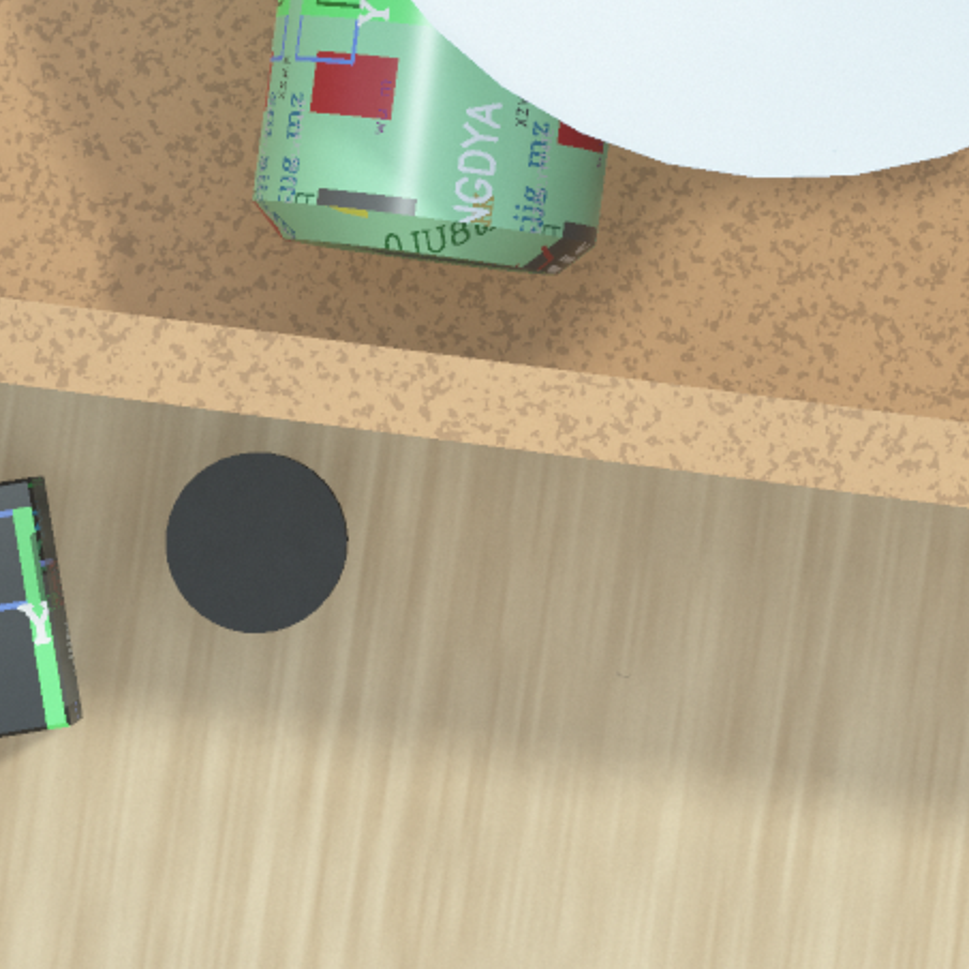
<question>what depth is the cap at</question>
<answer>It's about 1.12 m away.</answer>
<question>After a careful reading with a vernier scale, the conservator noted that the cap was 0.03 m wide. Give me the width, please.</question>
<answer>0.03 m, as you mentioned.</answer>
